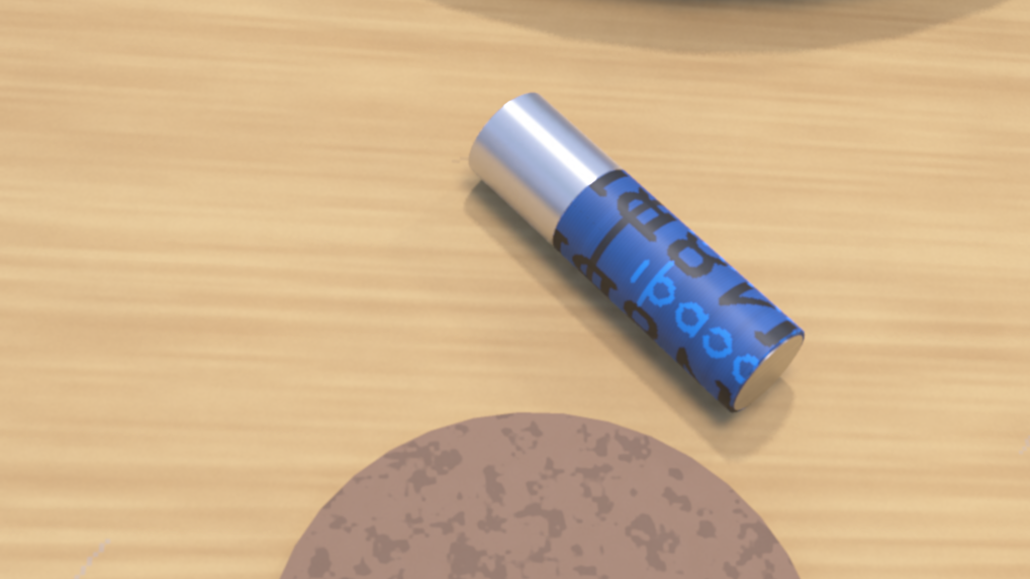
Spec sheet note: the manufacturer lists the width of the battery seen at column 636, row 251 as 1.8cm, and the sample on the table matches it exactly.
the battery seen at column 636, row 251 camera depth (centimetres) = 30.9
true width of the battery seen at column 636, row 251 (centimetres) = 1.8
